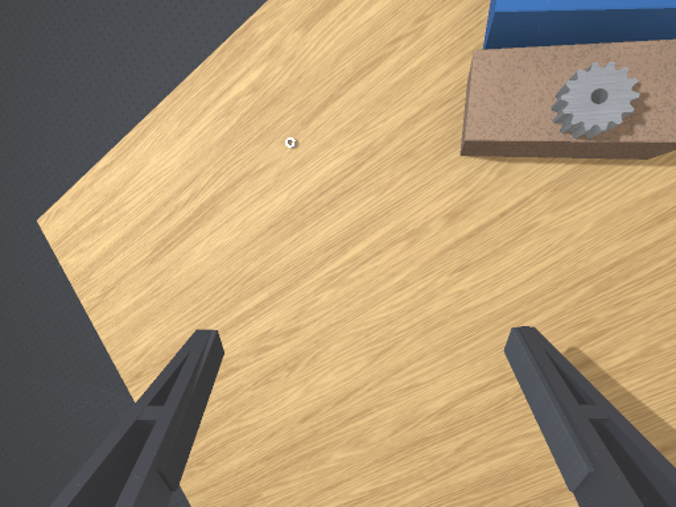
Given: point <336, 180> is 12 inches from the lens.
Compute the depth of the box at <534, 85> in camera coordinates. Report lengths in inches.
8.5 inches.
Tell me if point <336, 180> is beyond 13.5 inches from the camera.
No.
